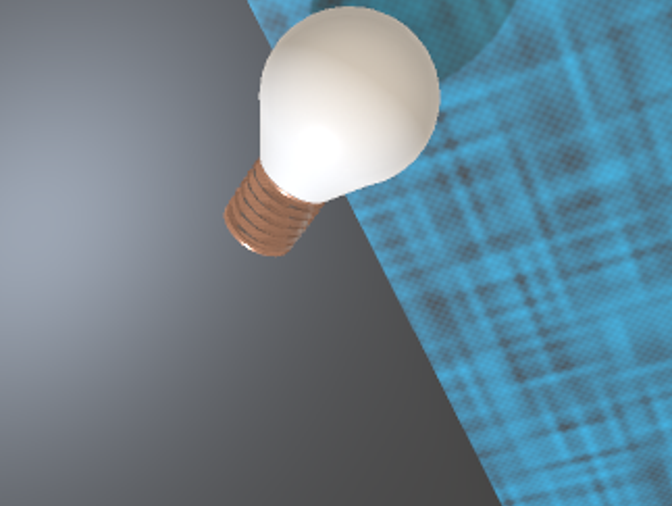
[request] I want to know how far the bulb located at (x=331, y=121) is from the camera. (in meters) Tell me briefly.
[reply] Somewhere near 0.181 m.
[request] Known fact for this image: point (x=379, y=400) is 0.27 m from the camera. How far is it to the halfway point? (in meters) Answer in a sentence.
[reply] That comes to 0.135 m.
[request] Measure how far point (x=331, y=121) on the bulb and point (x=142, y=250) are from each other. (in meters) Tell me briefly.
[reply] Straight line: 0.085 m.
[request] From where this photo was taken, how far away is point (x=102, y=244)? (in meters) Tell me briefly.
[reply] 0.248 m from the camera.
